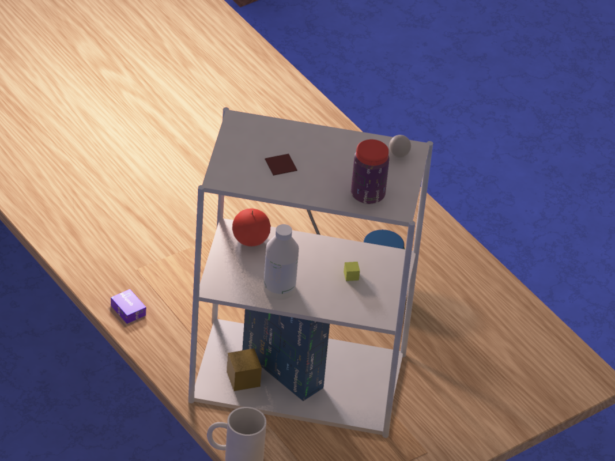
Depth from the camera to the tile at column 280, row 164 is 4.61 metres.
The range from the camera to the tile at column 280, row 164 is 4.61 metres.
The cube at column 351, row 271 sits 4.78 metres from the camera.
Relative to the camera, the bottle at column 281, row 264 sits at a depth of 4.69 metres.
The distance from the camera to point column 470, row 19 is 7.05 metres.
